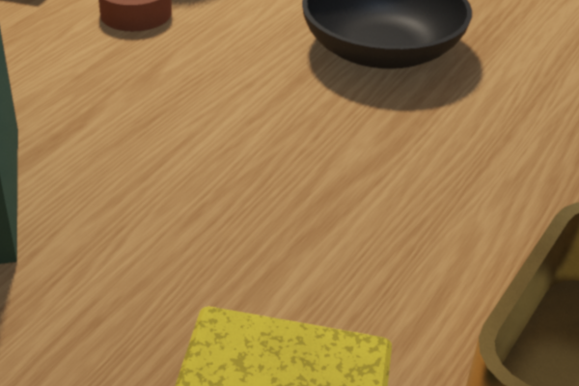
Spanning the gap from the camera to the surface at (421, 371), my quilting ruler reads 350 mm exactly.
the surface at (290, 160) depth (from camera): 444 mm
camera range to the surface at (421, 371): 350 mm
